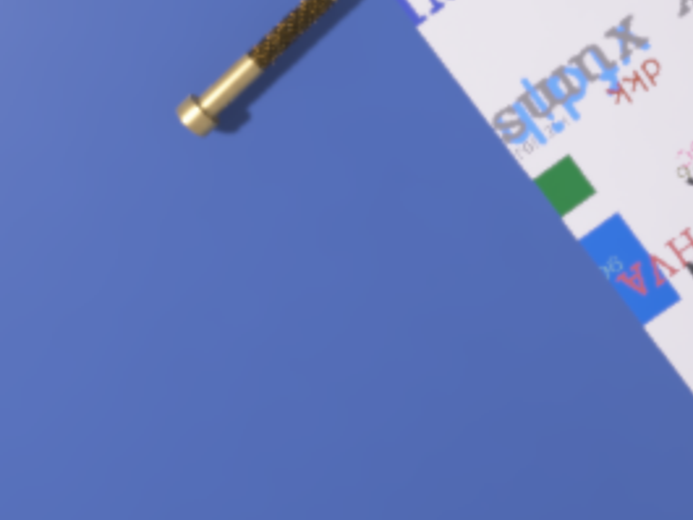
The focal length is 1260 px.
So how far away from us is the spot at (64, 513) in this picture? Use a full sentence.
The z-distance from the camera to the spot at (64, 513) is 22.9 cm.
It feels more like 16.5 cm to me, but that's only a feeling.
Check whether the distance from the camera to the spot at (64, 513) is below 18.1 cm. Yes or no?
no
